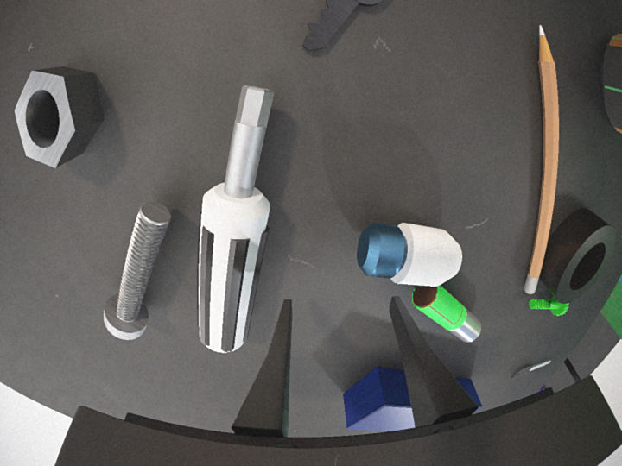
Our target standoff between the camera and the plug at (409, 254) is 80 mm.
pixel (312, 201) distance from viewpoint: 97 mm
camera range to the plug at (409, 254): 88 mm
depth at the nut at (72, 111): 59 mm
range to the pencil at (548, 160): 83 mm
